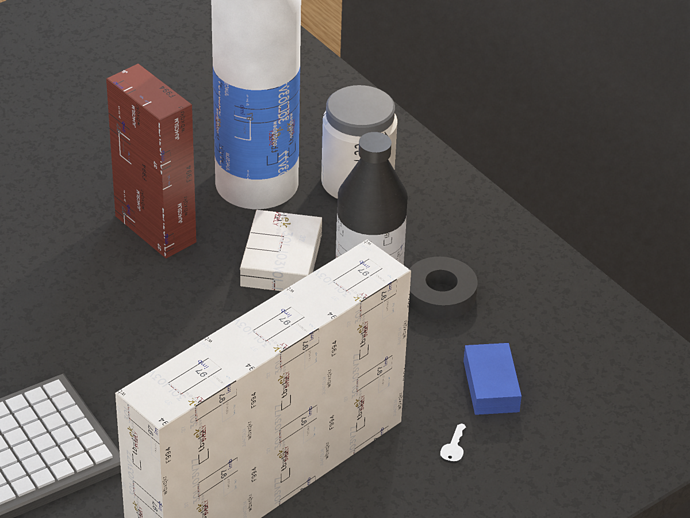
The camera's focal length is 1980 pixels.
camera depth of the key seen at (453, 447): 1.82 m
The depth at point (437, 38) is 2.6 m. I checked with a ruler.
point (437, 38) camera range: 2.6 m
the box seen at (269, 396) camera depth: 1.69 m
